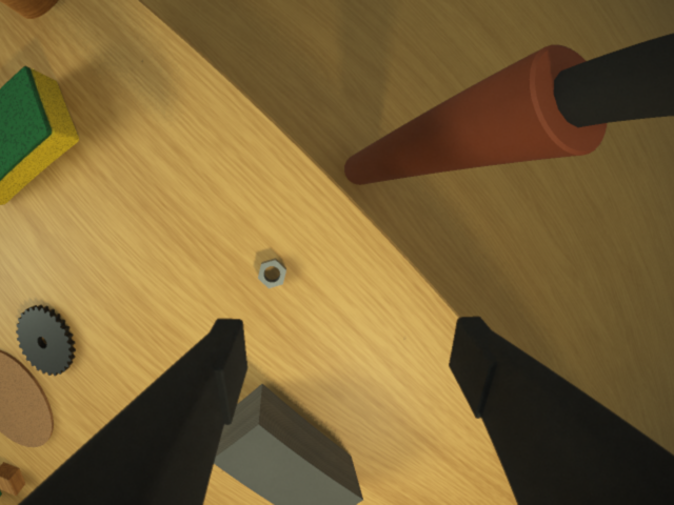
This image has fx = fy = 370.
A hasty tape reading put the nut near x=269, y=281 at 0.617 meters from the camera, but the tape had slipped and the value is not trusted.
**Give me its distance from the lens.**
The z-distance from the camera to the nut near x=269, y=281 is 0.224 meters.

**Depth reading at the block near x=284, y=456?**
Along the camera's viewing axis, the block near x=284, y=456 is 0.197 meters out.

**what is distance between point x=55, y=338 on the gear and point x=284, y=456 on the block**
The direct distance between point x=55, y=338 on the gear and point x=284, y=456 on the block works out to 0.185 meters.

